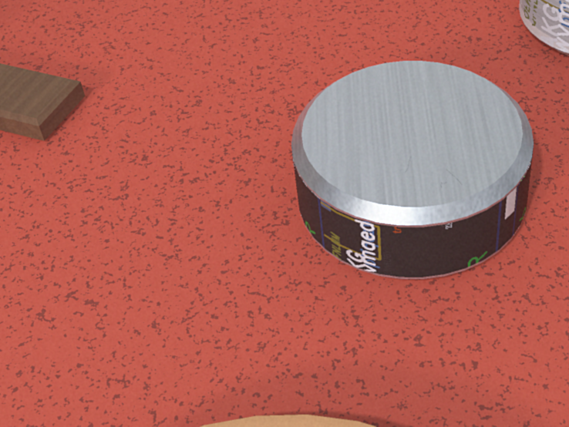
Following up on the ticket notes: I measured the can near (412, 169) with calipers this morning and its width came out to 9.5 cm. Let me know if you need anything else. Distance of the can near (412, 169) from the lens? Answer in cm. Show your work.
True size = 9.5 cm (as stated)
Opposite edges: (294, 169), (530, 169)
Size in the image = 530 - 294 = 236 px
Focal length: about 950 px
Distance from the camera = focal length * true size / size in the image = 950 * 9.5 / 236 = 38.2 cm
